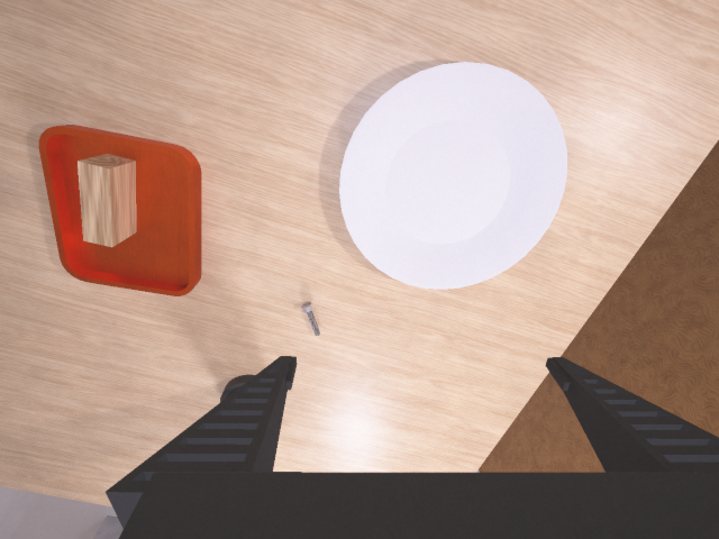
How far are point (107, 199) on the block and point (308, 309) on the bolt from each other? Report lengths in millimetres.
A string stretched from point (107, 199) on the block to point (308, 309) on the bolt would measure 248 millimetres.
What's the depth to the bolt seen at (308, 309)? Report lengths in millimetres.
Measured from the camera, the bolt seen at (308, 309) is 468 millimetres away.
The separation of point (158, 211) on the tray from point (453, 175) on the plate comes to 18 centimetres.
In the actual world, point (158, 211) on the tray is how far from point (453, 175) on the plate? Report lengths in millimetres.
Going straight from point (158, 211) on the tray to point (453, 175) on the plate covers 180 millimetres.
